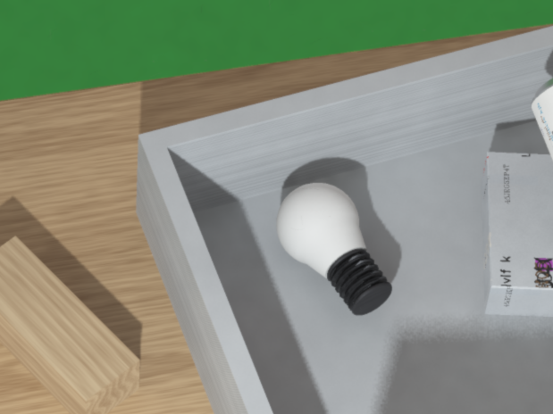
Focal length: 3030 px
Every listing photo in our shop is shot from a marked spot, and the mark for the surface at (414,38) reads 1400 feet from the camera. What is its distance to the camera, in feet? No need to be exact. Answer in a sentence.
That 1400 feet doesn't fit this picture. I'd estimate 9 feet.
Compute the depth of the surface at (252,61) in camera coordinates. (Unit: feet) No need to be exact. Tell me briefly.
Estimated at 9 feet.
